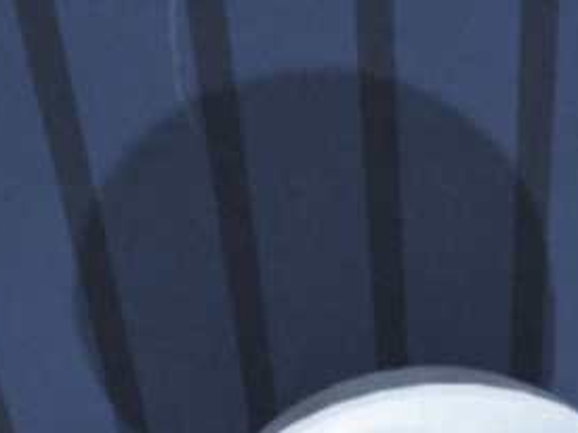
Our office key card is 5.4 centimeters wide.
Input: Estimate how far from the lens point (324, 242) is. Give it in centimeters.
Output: 21.4 centimeters
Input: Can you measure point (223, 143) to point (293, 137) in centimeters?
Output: 1.8 centimeters
